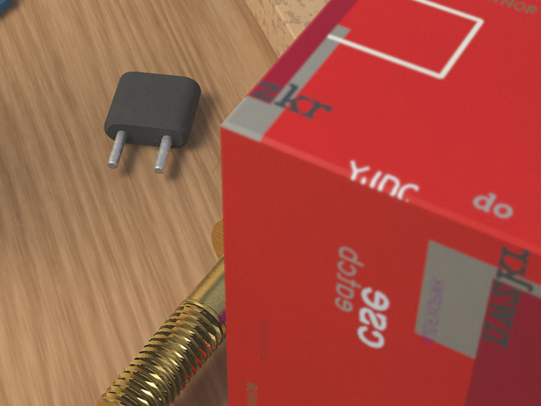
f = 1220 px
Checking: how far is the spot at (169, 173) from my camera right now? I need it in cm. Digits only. 49.9
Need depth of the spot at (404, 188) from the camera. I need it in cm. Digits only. 19.6
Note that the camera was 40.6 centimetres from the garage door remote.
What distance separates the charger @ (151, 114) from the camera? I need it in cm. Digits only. 50.2
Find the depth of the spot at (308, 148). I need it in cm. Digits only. 20.2
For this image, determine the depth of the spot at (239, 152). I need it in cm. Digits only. 20.9
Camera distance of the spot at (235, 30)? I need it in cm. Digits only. 56.2
